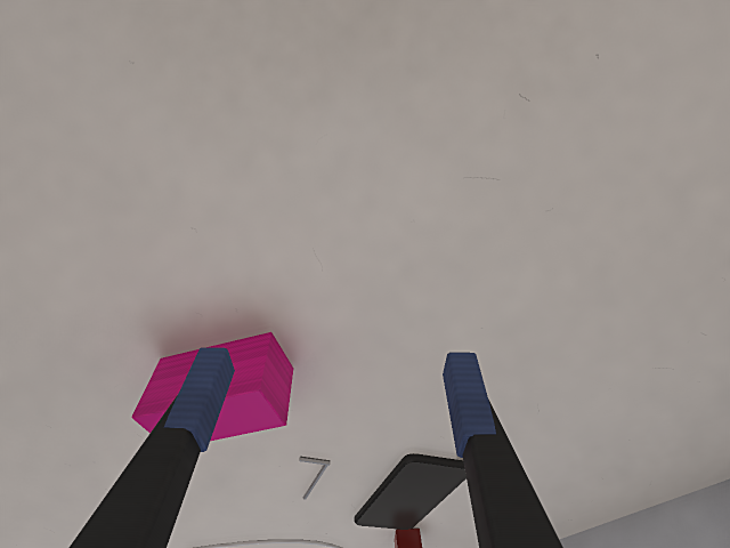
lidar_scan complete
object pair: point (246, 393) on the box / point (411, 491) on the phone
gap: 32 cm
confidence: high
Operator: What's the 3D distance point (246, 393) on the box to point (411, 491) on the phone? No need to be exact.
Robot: 32 cm.
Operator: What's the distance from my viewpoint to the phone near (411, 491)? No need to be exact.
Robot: 48 cm.
